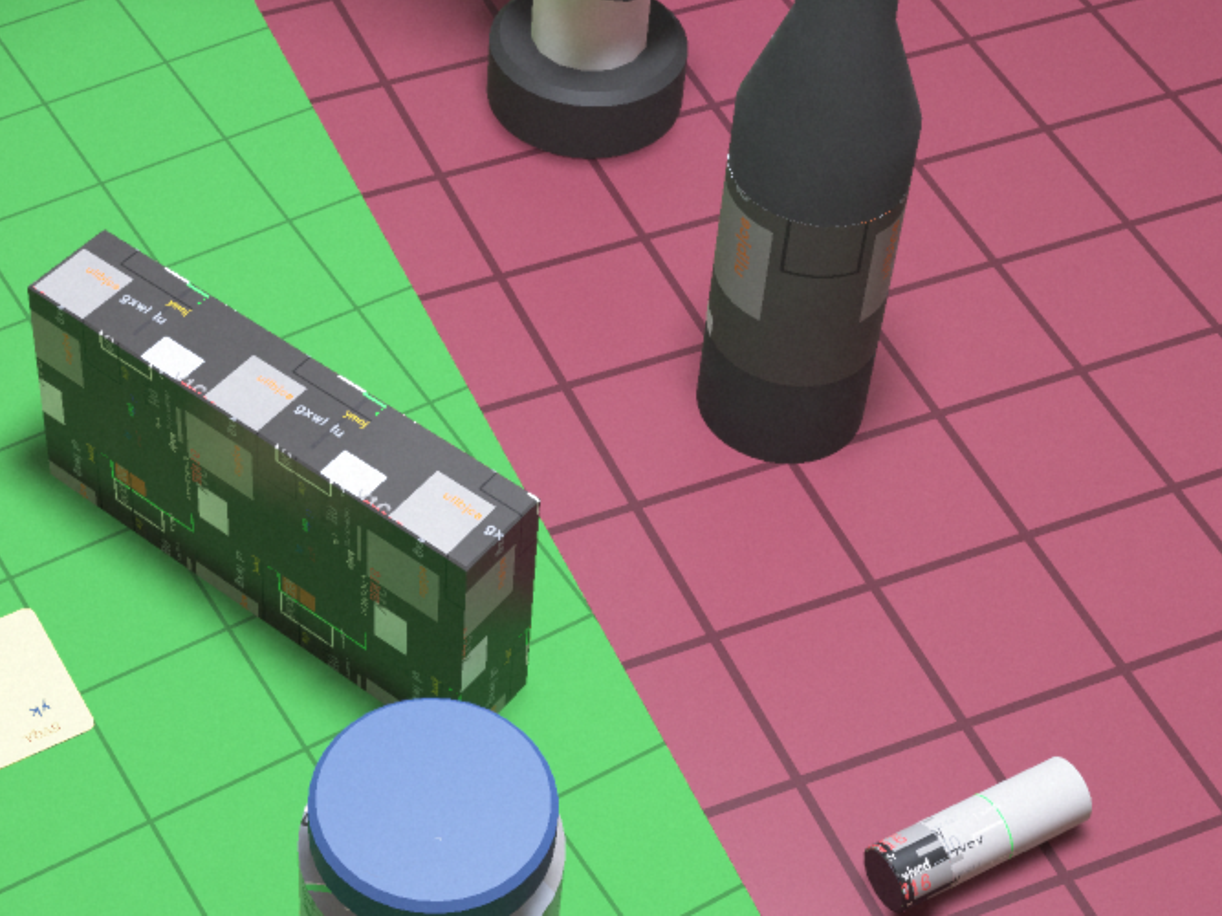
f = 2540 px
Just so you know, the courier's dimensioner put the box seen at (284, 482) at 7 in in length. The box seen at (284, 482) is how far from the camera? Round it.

Approximately 29 in

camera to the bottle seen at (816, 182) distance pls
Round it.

Approximately 30 in

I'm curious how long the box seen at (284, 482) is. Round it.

7 in

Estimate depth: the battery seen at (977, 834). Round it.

Approximately 28 in

